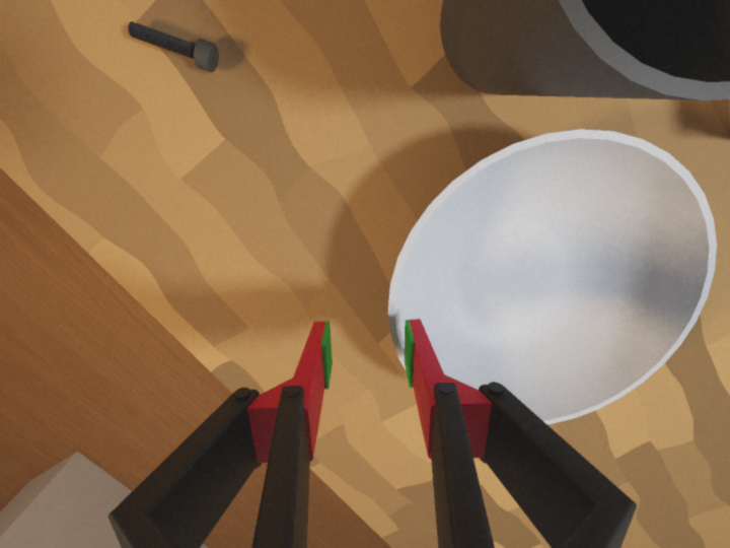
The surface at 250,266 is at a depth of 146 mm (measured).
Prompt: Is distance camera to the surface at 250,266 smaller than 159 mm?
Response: yes

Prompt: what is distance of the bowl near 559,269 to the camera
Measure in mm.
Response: Depth: 147 mm.

